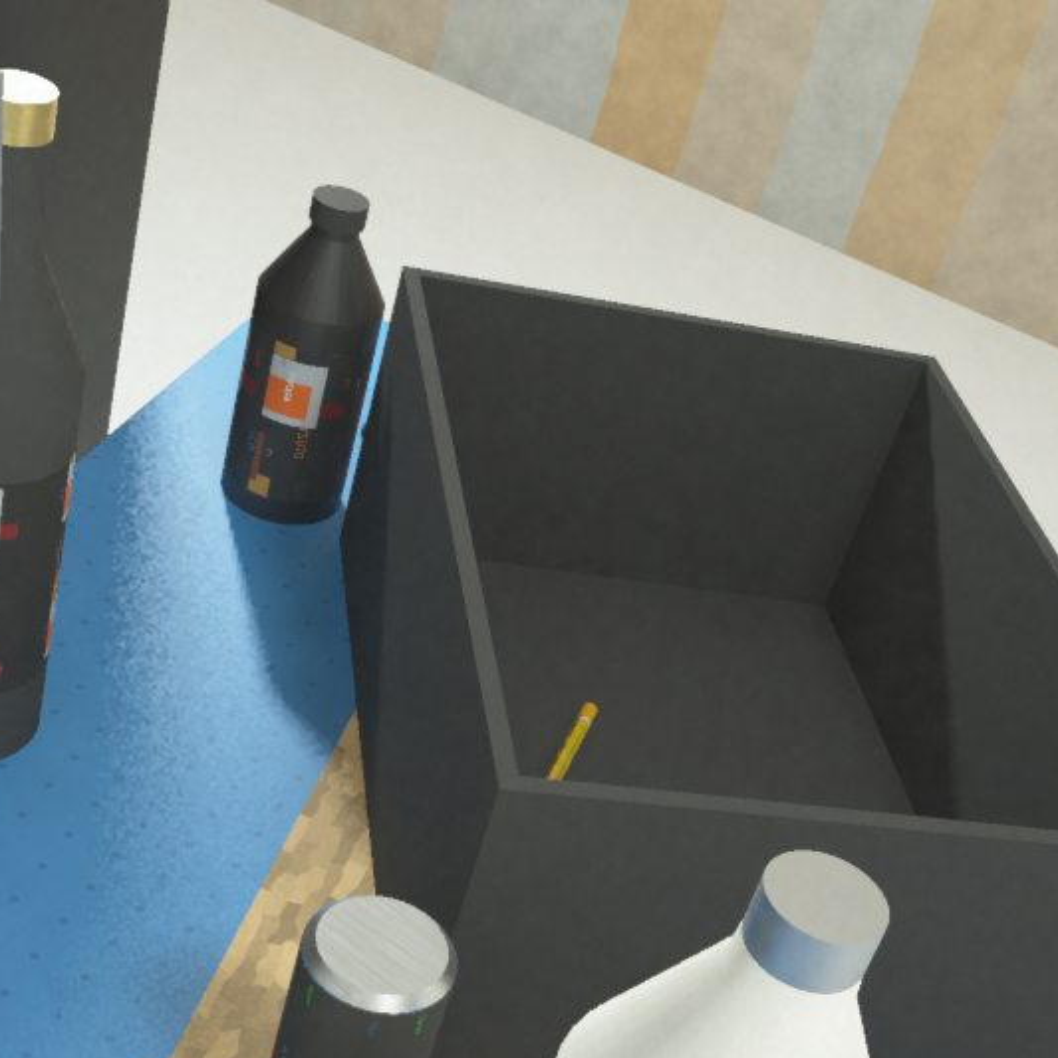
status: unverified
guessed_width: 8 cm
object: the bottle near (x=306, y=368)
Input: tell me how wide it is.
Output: 6.6 cm
